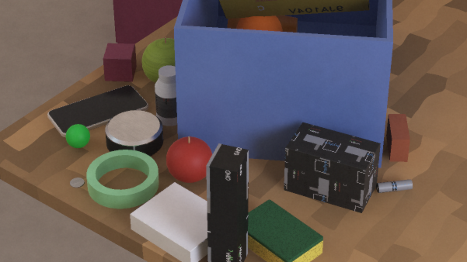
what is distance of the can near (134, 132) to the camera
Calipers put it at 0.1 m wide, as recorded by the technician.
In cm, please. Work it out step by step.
Actual size ≈ 10.0 cm (from the question)
Opposite edges: (105, 128), (162, 135)
Size in pixels = sqrt((162 - 105)^2 + (135 - 128)^2) = 57 px
Focal length ≈ 1040 px
Distance from the camera = focal length * actual size / size in pixels = 1040 * 10.0 / 57 = 182.5 cm
